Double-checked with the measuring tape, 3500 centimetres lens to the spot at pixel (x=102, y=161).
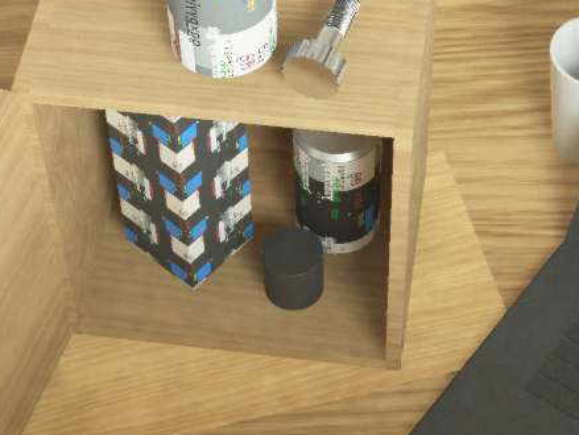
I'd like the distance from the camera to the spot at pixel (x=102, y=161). That 3500 centimetres doesn't fit this picture. I'd estimate 134 centimetres.
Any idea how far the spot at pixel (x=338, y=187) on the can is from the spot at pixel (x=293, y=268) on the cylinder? 6.9 centimetres
